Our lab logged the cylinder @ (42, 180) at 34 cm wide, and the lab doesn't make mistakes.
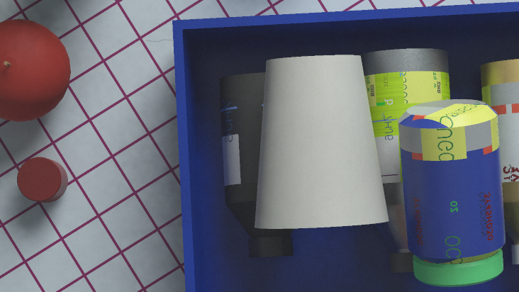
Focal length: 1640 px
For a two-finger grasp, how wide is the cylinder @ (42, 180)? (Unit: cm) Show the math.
34 cm can't be right, so I'll go by the picture.
Distance: about 110.7 cm
Endpoints: (17, 180), (67, 180)
Apparent span = 67 - 17 = 50 px
Actual span = distance * apparent span / focal length = 110.7 * 50 / 1640 = 3.4 cm
